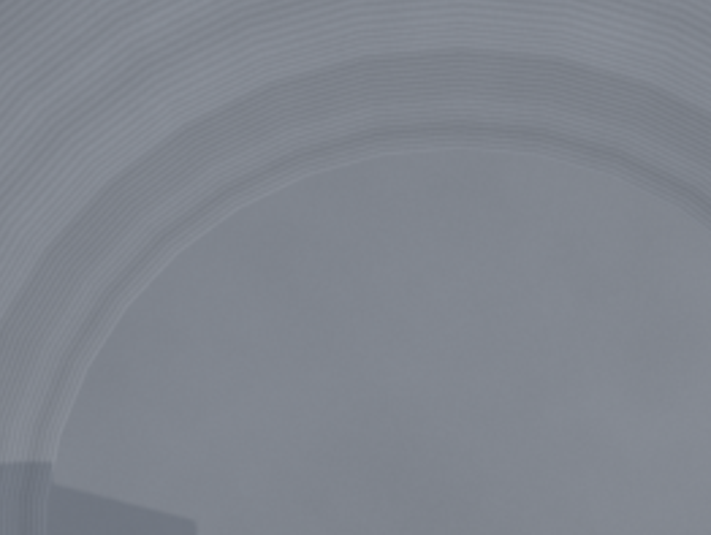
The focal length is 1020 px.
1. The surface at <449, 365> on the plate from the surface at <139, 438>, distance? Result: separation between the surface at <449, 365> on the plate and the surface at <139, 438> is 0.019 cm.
About 5.8 cm, going by the photo. Is 0.019 cm a typo?
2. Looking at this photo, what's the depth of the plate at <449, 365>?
18.3 cm or so.
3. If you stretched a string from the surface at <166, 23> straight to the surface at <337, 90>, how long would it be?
roughly 2.9 cm
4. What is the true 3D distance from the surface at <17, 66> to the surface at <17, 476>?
It's about 7.1 cm.
